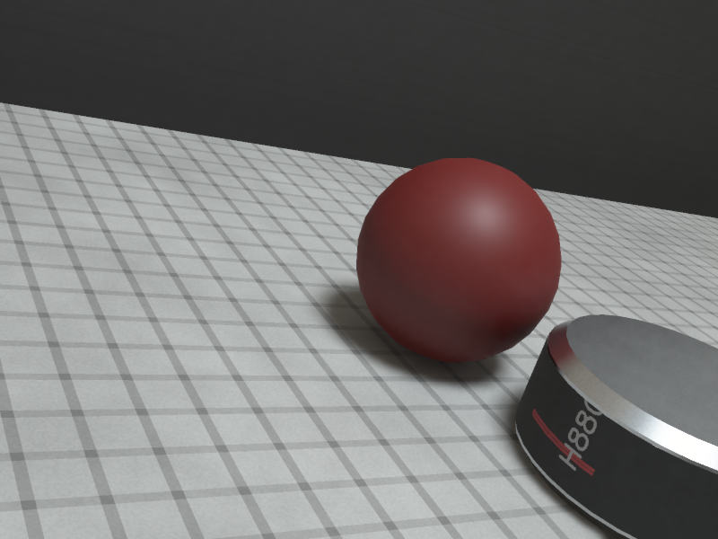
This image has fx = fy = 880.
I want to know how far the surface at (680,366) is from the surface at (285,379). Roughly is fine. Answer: 5 inches.
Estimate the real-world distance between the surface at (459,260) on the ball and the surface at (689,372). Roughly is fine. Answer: 3 inches.
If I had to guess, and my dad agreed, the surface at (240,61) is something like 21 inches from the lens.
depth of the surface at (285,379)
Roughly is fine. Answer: 10 inches.
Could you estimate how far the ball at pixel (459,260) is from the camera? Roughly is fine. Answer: 10 inches.
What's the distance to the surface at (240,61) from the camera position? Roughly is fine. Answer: 22 inches.
